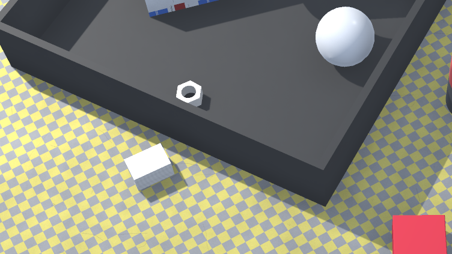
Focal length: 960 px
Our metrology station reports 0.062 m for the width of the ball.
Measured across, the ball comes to 0.062 m.
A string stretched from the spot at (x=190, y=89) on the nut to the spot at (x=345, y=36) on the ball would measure 0.179 m.
